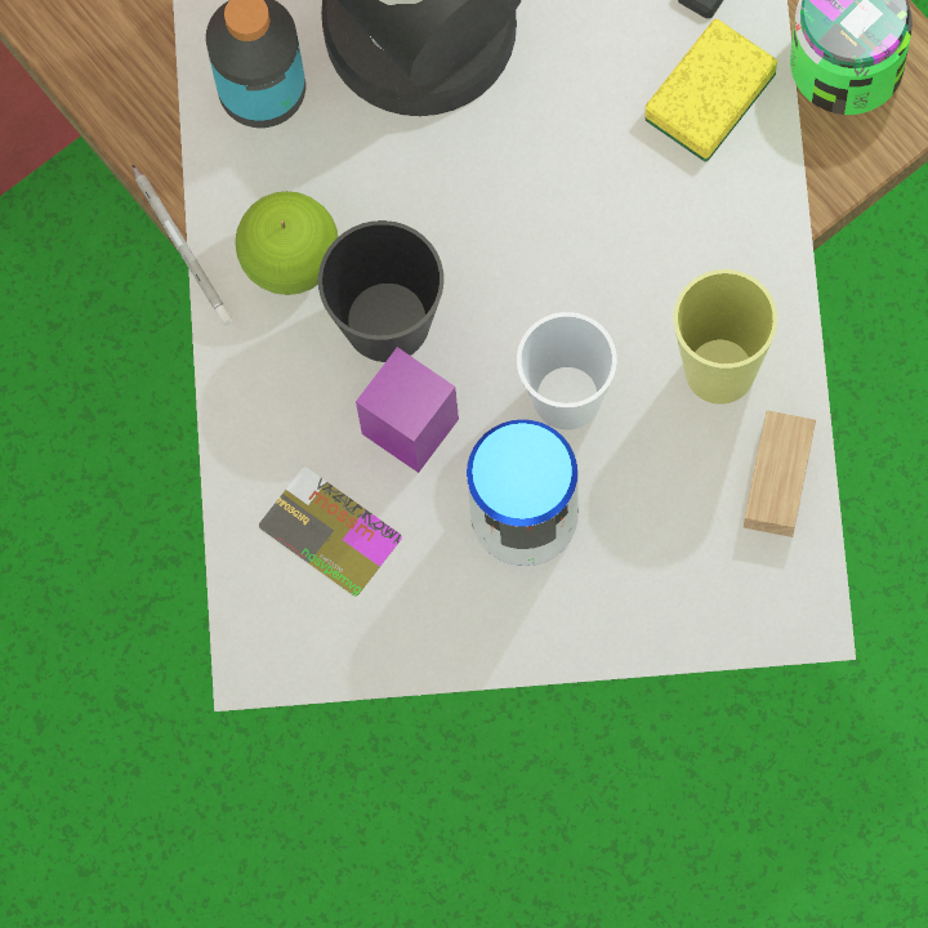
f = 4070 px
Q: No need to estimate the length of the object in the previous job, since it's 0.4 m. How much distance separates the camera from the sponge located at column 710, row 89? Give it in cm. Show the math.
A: Actual size ~ 5.8 cm
Endpoints: (678, 64), (742, 114)
Size in pixels = sqrt((742 - 678)**2 + (114 - 64)**2) = 81 px
Depth = focal length * actual size / size in pixels = 4070 * 5.8 / 81 = 291.4 cm
